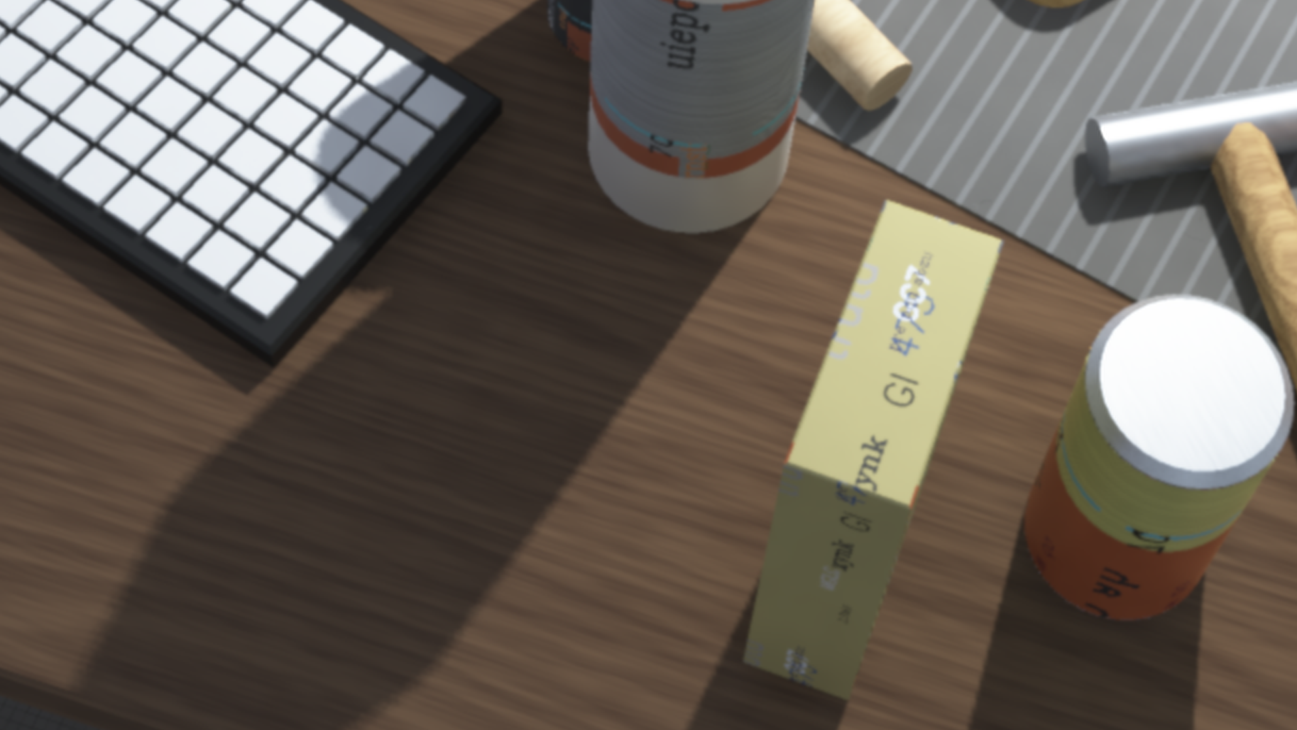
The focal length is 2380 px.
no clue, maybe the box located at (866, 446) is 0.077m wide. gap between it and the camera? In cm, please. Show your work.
Real size ≈ 3.8 cm
Edge pixels: (799, 426), (927, 470)
Size in the image = √((927 - 799)² + (470 - 426)²) = 135 px
Depth = focal length · real size / size in the image = 2380 · 3.8 / 135 = 67.0 cm
